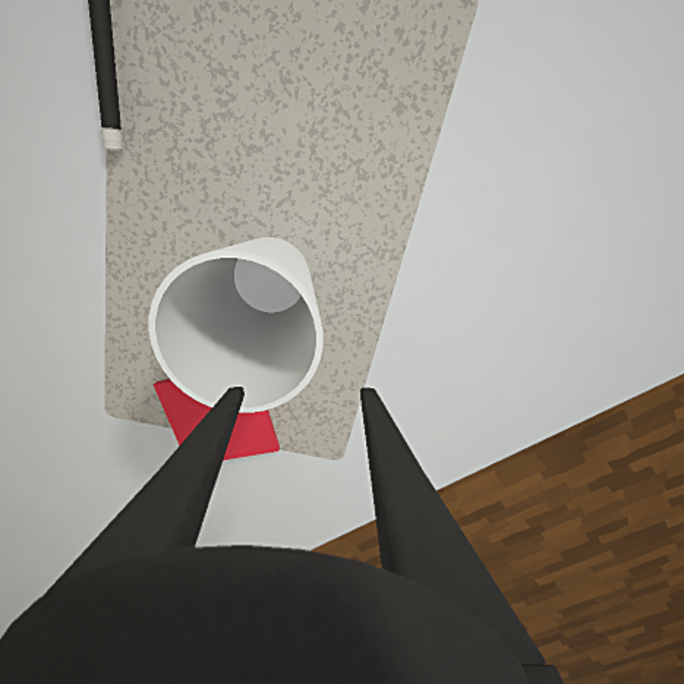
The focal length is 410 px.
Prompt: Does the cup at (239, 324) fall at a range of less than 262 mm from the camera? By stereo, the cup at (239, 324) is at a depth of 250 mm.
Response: Yes

